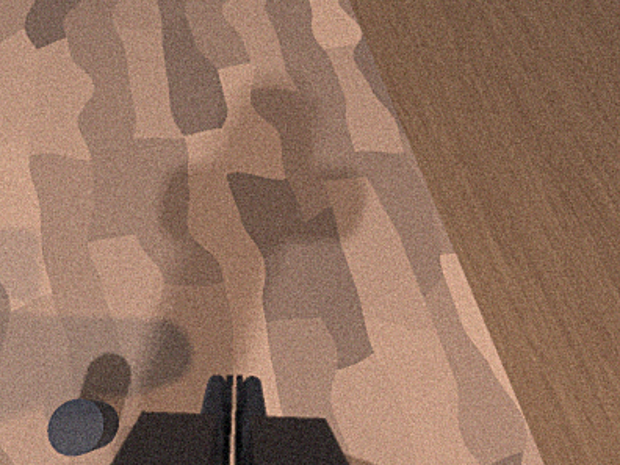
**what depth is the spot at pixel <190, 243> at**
0.314 m

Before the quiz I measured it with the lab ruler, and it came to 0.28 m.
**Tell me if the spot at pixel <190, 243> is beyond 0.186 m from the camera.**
yes

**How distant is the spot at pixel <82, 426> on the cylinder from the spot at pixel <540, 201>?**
1.579 m

